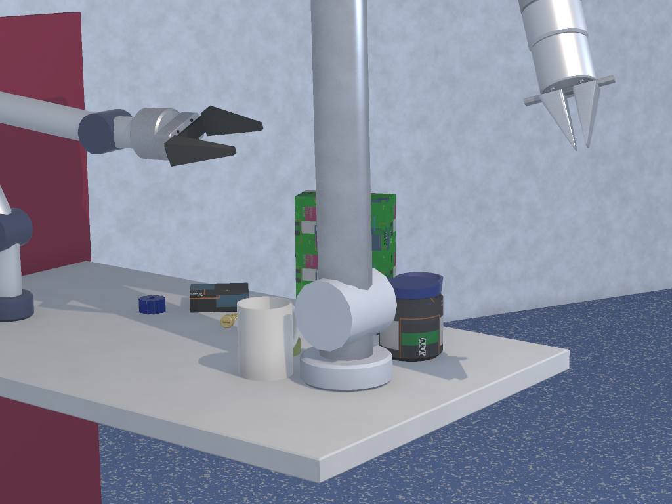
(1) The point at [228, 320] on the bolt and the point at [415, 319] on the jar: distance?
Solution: 33 centimetres
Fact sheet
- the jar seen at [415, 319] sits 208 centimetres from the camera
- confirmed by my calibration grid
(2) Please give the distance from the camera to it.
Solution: 208 centimetres
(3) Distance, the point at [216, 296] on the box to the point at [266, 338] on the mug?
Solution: 38 centimetres
